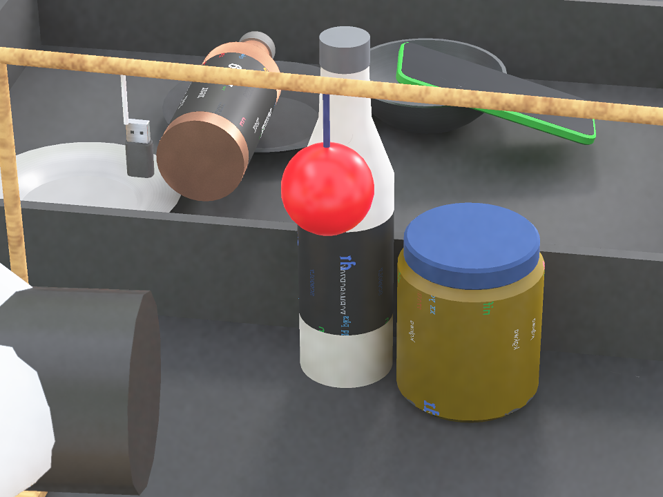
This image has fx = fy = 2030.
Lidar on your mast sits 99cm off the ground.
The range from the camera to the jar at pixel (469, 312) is 121cm.
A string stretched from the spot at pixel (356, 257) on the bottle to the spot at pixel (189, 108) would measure 25cm.
